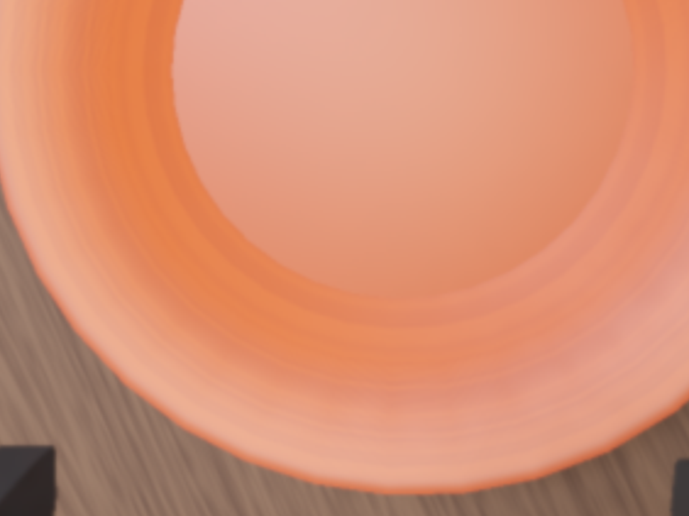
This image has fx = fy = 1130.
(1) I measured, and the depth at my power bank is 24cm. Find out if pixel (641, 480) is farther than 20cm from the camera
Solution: yes
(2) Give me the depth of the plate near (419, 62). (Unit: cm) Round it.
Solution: around 28cm
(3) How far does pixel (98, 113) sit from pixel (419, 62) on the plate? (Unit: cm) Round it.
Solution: around 8cm
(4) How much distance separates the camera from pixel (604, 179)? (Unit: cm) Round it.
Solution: around 28cm
